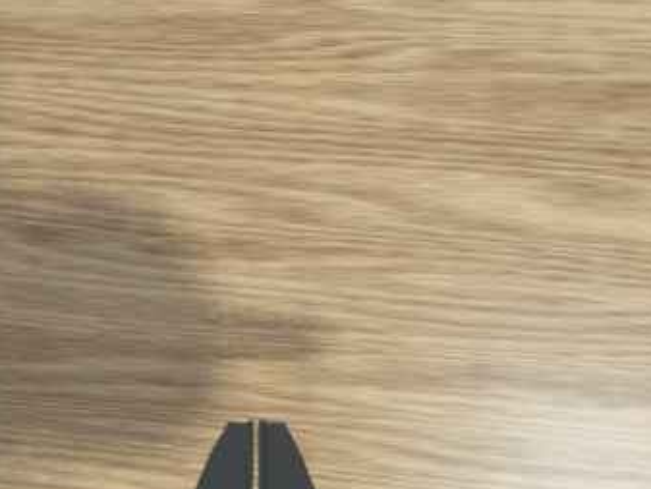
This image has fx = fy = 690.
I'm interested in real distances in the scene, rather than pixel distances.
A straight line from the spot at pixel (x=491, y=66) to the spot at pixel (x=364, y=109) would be 3.6 cm long.
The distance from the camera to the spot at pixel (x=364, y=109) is 19.6 cm.
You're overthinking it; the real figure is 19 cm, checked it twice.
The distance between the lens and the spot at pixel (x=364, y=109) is 19 cm.
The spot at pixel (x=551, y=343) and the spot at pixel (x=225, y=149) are 10.2 cm apart.
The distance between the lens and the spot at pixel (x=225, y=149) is 19.1 cm.
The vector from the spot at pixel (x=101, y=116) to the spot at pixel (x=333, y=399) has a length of 10.2 cm.
